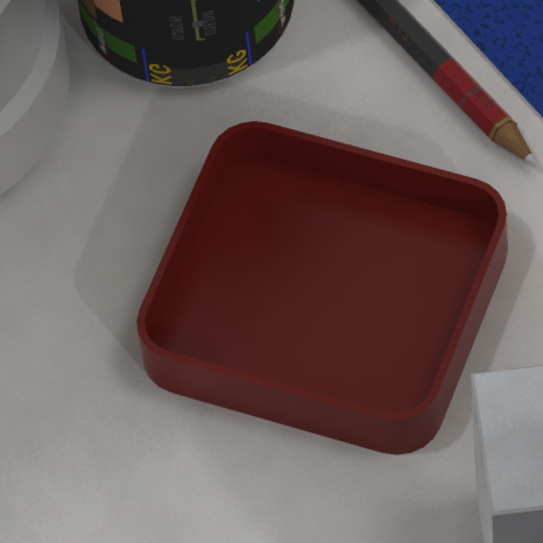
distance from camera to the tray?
It's about 4 ft away.
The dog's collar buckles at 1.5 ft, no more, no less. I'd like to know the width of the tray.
It measures about 0.3 ft.
